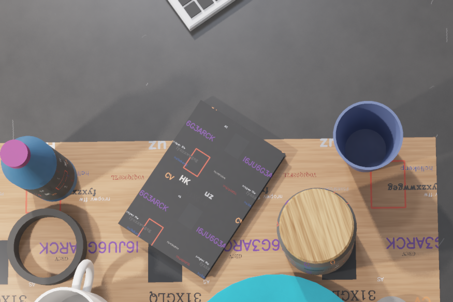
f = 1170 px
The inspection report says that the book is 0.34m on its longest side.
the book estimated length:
0.34m
